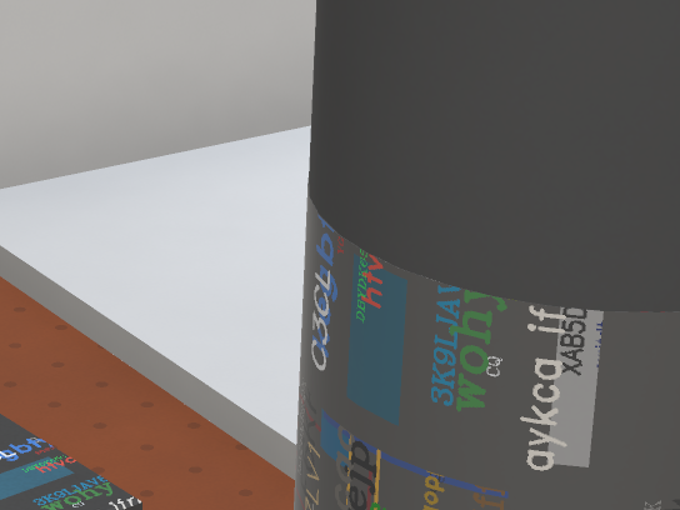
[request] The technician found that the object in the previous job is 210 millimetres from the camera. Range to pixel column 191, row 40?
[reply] 703 millimetres
